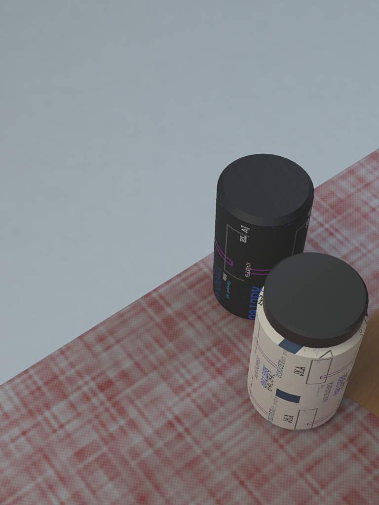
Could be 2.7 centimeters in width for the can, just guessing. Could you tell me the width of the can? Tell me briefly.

The width across the can works out to 6.4 centimeters.

